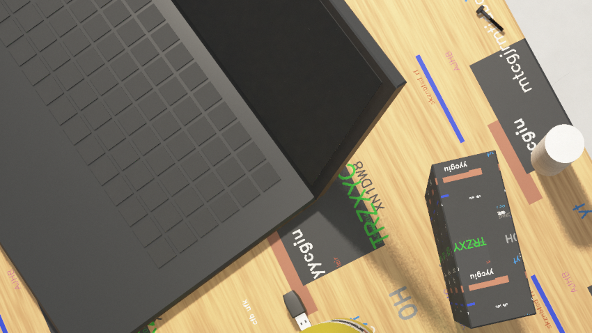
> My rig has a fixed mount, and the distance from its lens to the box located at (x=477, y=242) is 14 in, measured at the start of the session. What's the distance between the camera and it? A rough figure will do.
14 in
